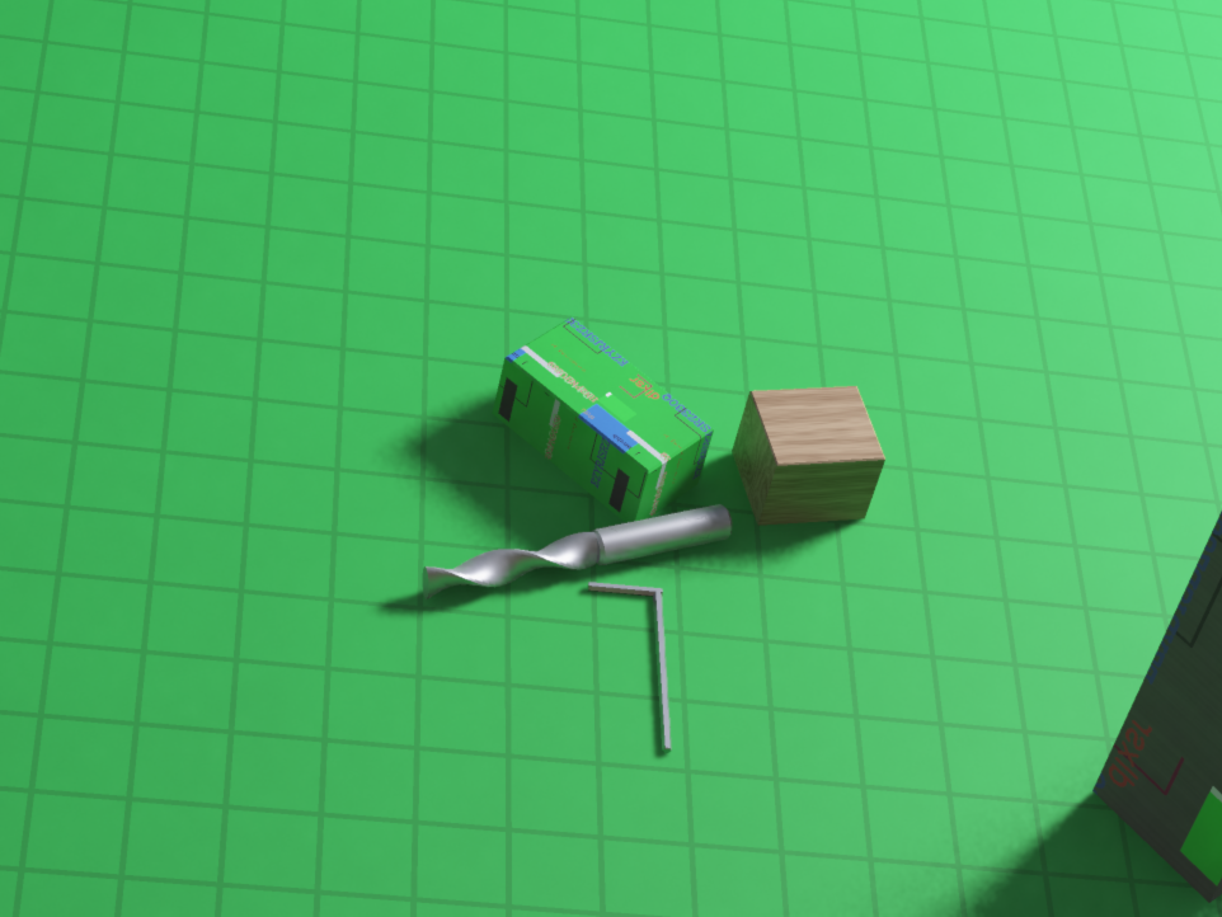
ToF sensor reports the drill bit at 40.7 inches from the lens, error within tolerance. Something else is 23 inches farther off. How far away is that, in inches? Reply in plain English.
That comes to 63.7 inches.
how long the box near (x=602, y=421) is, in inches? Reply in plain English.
2.8 inches end to end.
